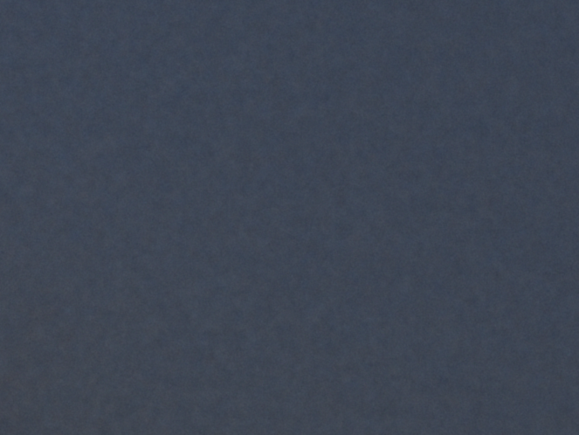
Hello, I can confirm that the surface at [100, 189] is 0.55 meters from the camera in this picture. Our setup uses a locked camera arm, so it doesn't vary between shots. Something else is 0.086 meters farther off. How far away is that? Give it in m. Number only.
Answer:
0.636
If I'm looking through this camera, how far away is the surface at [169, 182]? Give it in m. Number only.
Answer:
0.51
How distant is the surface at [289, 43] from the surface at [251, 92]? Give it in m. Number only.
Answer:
0.026
